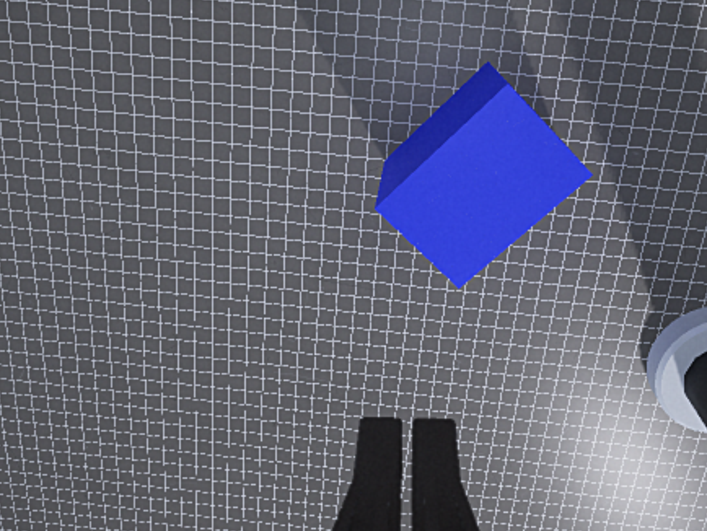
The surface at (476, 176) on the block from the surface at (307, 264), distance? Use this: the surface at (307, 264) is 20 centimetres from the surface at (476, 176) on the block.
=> 20 centimetres
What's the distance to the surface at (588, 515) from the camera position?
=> 60.4 centimetres
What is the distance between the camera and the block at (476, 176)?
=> 36.4 centimetres
